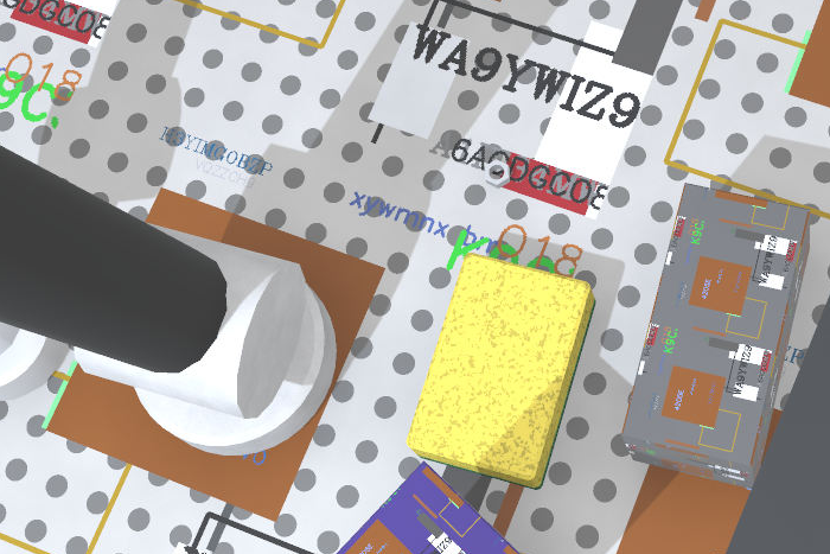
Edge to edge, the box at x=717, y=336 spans 0.066 meters.
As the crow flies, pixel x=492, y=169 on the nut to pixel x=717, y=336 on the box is 0.18 meters.
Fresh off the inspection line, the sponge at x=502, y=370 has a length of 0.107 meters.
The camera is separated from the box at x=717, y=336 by 0.917 meters.
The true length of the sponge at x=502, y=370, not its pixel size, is 0.107 meters.
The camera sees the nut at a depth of 1.033 meters.
